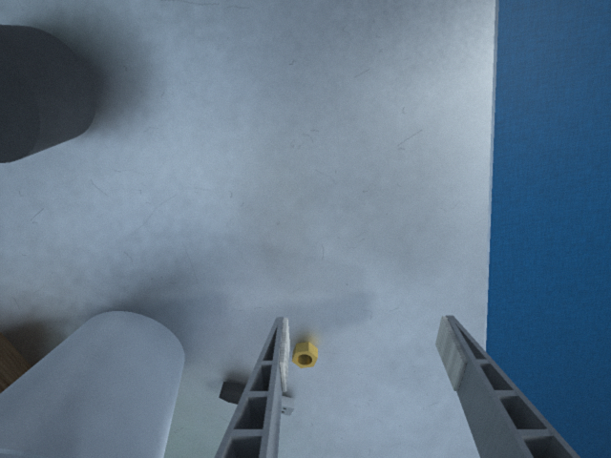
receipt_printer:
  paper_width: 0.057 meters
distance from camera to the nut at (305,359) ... 0.195 meters
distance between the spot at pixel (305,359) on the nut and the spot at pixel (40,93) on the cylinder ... 0.168 meters
